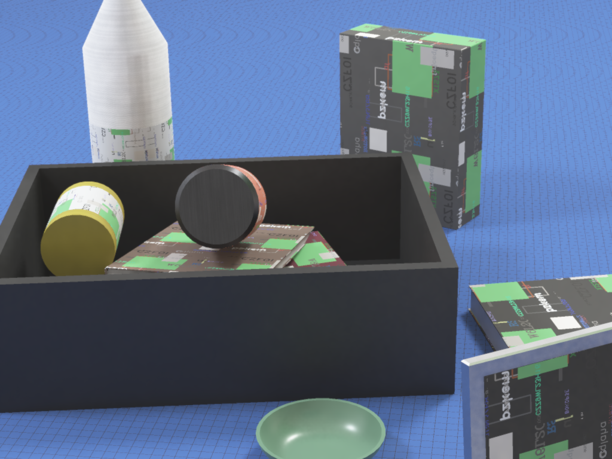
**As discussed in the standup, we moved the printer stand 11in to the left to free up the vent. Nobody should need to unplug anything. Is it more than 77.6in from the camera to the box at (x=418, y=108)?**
no

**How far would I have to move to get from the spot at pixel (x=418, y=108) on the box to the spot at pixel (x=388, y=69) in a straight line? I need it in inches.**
2.2in

